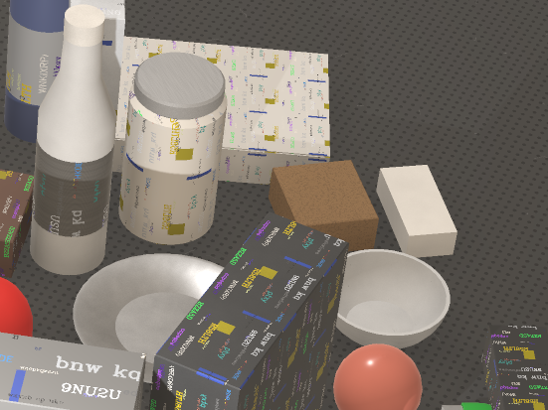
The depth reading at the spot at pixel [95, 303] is 2.1 m.
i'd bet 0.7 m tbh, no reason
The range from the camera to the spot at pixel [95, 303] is 2.1 m.
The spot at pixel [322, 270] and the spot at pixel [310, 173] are 0.4 m apart.
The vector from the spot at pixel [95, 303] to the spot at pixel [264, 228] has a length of 0.3 m.
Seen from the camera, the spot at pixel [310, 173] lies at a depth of 2.2 m.
